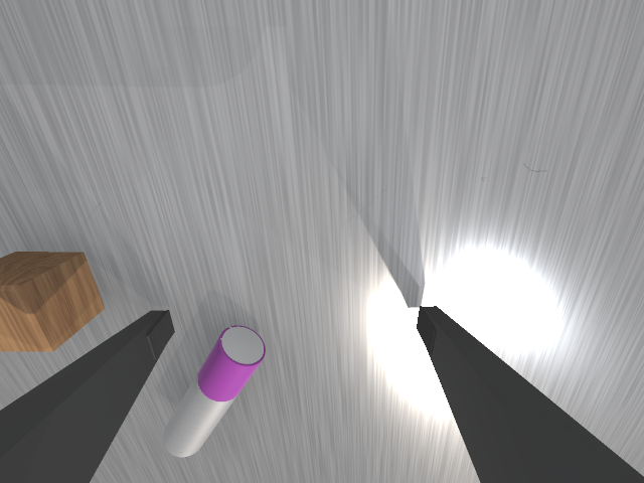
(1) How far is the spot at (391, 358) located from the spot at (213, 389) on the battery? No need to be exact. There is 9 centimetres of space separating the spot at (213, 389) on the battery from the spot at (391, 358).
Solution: 9 centimetres
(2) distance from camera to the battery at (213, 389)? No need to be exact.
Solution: 12 centimetres
